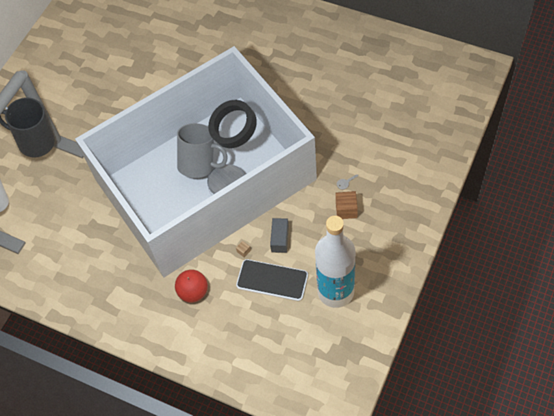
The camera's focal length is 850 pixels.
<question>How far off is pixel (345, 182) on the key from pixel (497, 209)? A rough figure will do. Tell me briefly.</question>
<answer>Estimated: 0.9 meters.</answer>
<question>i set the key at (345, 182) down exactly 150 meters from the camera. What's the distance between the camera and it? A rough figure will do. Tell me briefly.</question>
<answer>150 meters can't be right. It looks like about 1.9 meters.</answer>
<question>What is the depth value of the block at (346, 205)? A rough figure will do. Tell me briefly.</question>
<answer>The depth is 1.8 meters.</answer>
